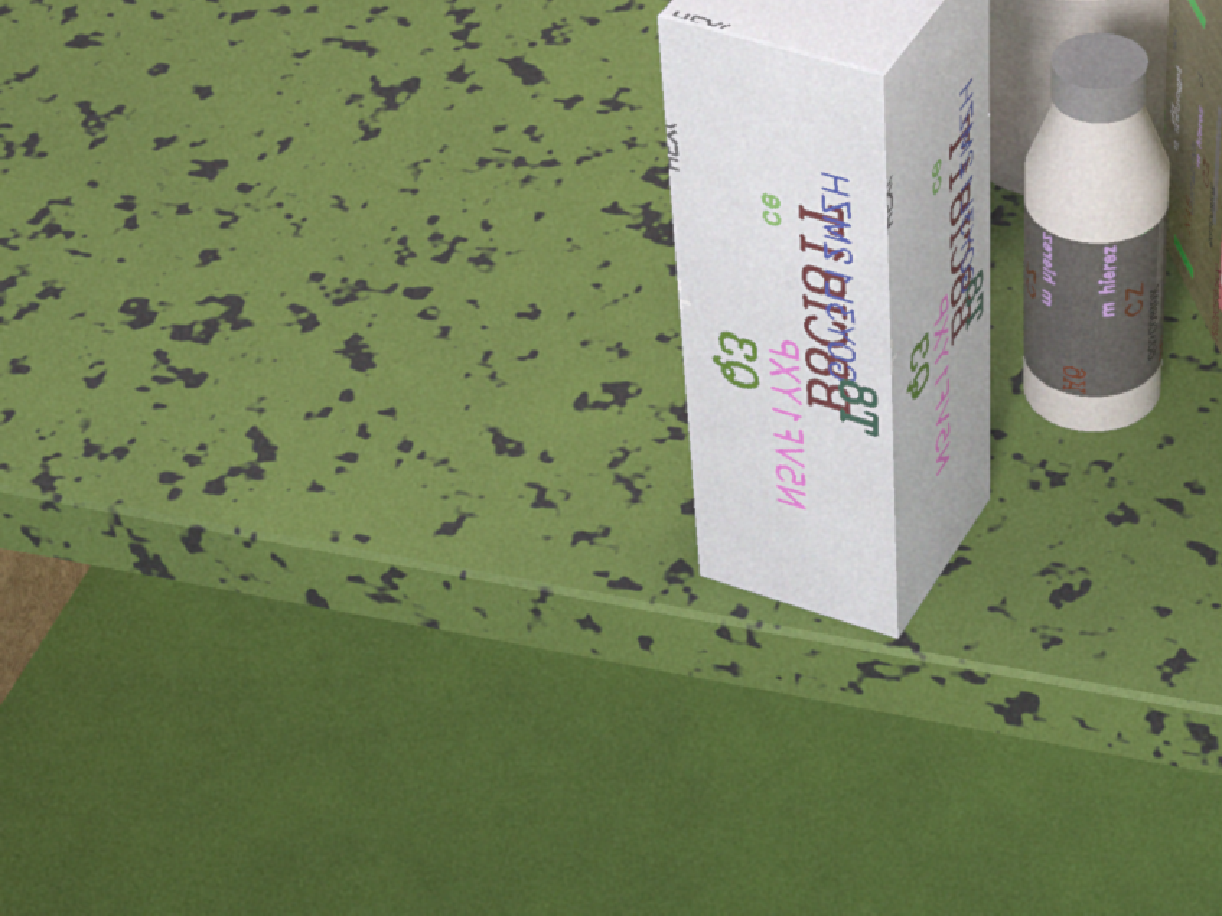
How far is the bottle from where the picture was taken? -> Somewhere near 1103 mm.
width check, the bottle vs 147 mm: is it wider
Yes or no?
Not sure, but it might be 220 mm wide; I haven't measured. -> no
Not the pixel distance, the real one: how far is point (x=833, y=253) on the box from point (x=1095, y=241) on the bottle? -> It's about 136 mm.
